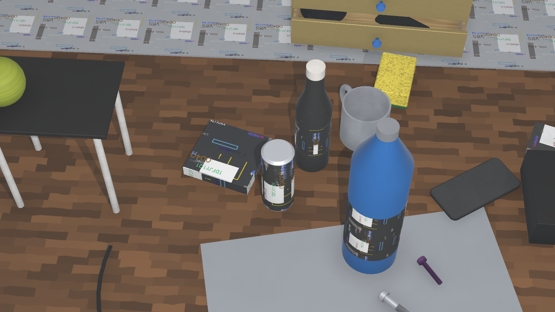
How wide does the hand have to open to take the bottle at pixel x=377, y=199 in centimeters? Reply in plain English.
8.4 cm or so.
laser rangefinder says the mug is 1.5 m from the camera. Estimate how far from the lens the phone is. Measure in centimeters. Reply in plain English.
It's 140.8 cm away.
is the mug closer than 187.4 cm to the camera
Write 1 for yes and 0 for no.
1
